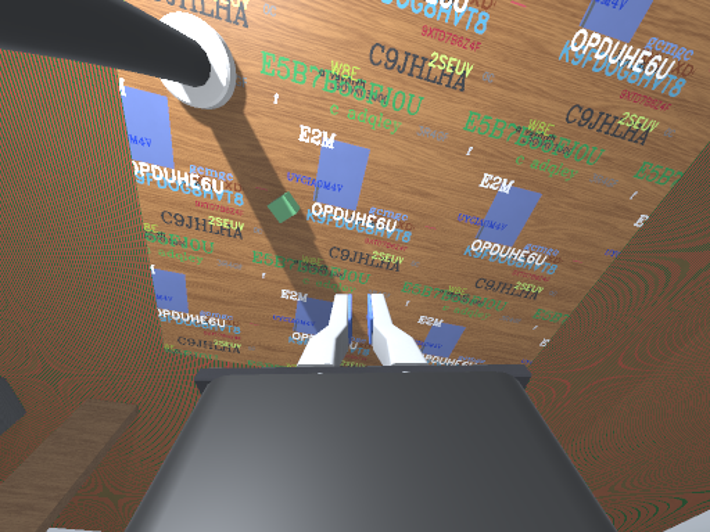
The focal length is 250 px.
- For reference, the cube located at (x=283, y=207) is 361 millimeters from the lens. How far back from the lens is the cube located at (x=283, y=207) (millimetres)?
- 361 millimeters
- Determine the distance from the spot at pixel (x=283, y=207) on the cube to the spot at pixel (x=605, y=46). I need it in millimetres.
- 449 millimeters
